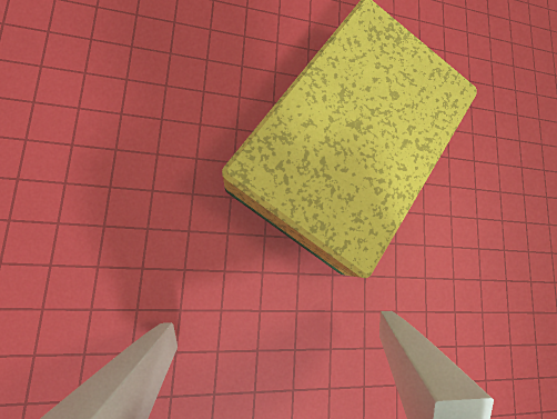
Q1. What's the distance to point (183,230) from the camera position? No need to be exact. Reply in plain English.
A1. The z-distance from the camera to point (183,230) is 13 cm.

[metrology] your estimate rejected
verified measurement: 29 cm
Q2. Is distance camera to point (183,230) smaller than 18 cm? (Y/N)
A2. N

